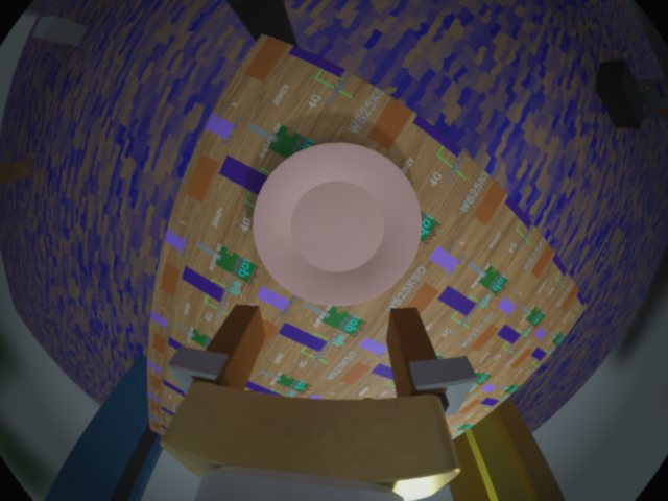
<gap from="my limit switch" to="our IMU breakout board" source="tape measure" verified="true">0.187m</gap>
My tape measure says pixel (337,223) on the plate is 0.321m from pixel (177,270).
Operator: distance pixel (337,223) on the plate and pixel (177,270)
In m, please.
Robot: 0.321
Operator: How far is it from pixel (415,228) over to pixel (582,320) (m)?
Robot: 3.39
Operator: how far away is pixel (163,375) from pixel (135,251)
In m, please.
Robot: 1.466
